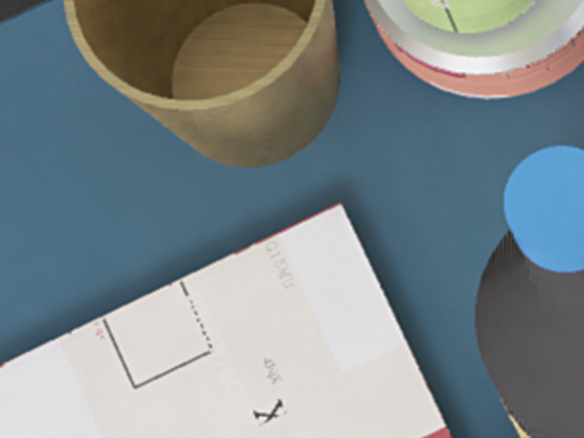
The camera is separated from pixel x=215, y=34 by 1.73 meters.
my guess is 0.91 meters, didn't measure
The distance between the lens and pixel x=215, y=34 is 1.73 meters.
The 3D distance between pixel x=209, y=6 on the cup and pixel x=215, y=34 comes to 0.01 meters.
